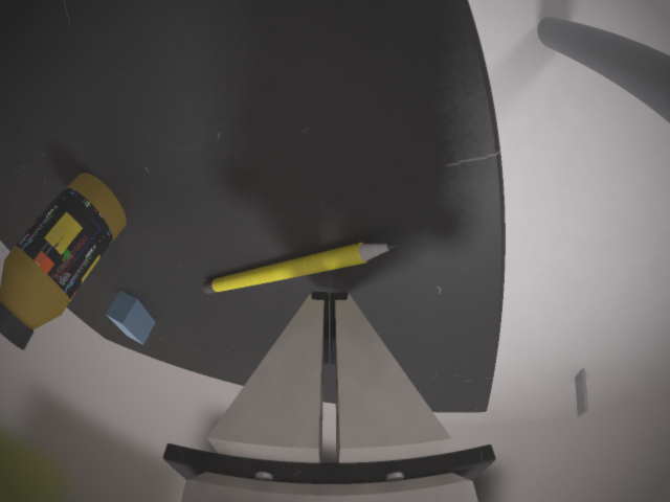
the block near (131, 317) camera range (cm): 26
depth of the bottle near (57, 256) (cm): 10
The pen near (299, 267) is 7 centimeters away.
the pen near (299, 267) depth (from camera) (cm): 7
